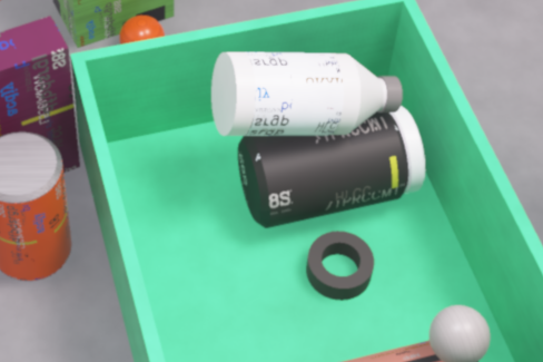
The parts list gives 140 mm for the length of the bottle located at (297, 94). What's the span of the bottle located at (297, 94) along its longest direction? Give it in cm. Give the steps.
Physical size = 14.0 cm, as given
So the length is 14.0 cm.
